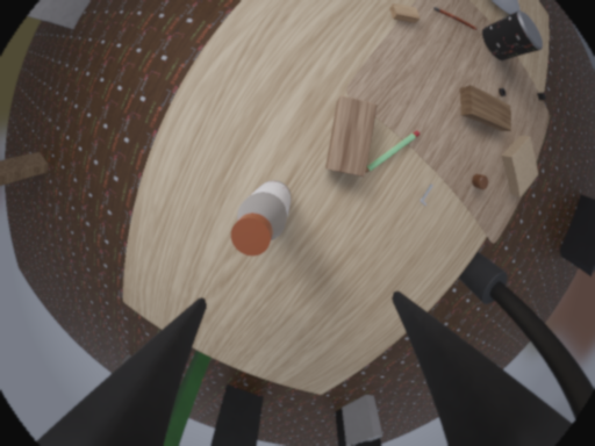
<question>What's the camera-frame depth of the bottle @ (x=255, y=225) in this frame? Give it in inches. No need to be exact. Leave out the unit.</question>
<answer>6</answer>
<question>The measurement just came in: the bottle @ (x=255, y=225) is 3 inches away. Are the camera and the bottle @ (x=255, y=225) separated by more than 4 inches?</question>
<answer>Nope.</answer>
